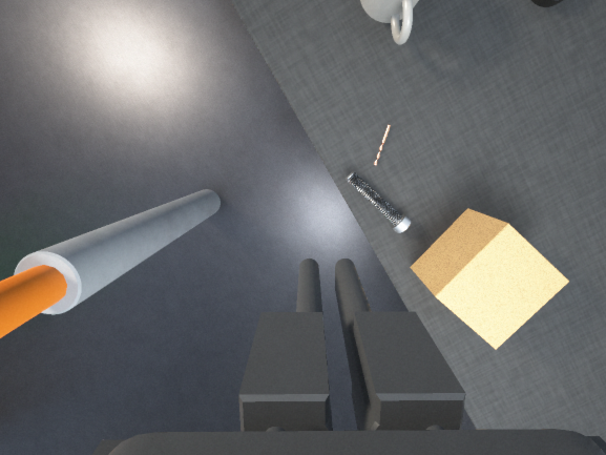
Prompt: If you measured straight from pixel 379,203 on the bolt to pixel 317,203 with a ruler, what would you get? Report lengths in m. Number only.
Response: 0.726

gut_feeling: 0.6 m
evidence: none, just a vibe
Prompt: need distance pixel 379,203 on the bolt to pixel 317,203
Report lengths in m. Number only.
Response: 0.726

